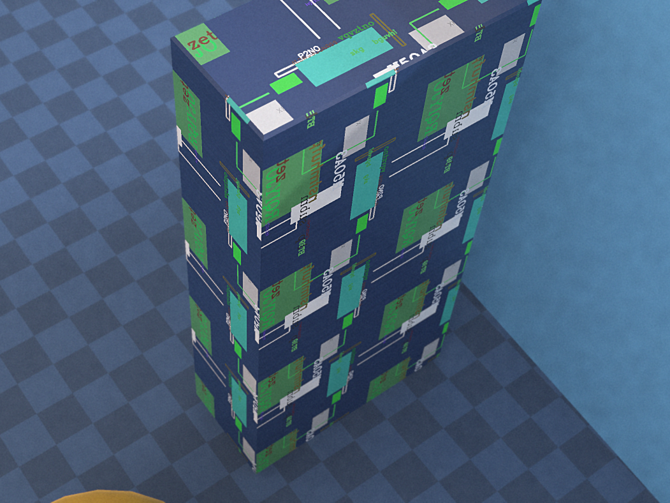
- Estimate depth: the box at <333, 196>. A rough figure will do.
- 0.28 meters.
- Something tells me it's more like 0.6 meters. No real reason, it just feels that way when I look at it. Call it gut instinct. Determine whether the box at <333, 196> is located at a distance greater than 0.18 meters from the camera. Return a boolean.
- True
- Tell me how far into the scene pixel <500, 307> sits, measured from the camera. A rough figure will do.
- 0.43 meters.
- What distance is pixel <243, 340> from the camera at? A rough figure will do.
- 0.33 meters.
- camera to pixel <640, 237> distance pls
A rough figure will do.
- 0.34 meters.
